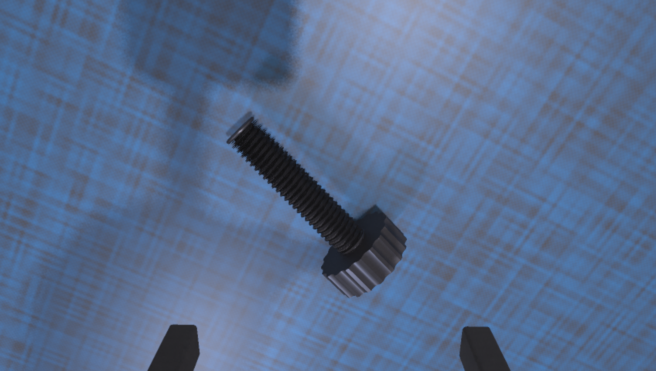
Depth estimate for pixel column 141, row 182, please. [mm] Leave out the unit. 227
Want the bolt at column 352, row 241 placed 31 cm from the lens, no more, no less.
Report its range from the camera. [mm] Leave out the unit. 210
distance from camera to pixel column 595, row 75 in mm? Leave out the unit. 210
